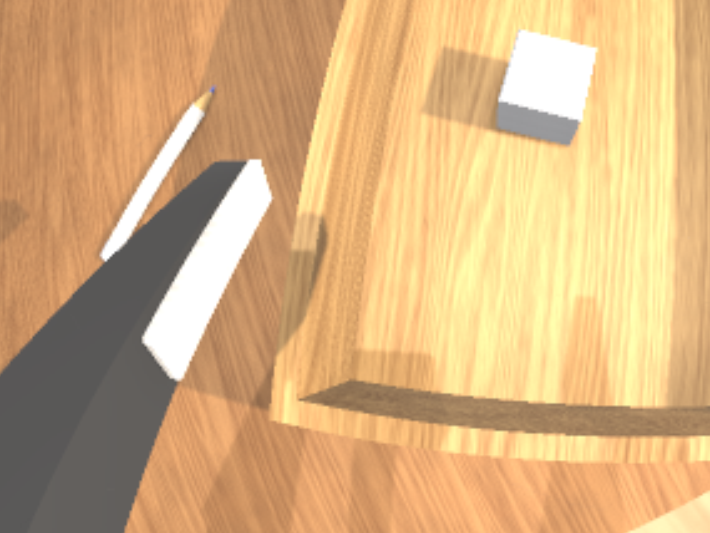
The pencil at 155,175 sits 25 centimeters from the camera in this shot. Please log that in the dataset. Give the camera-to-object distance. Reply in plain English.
I'll go with the given 25 centimeters.

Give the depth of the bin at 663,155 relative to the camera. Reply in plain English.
It's 20 centimeters away.

